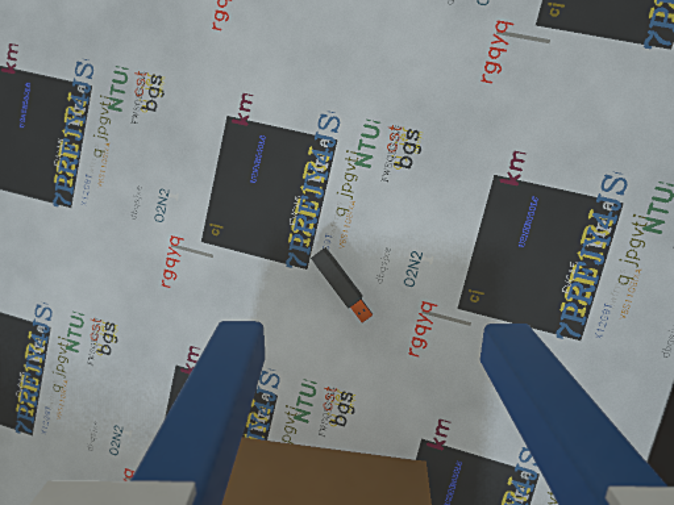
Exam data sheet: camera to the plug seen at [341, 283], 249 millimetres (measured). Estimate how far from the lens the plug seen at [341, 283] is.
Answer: No need to estimate: it's 249 millimetres.
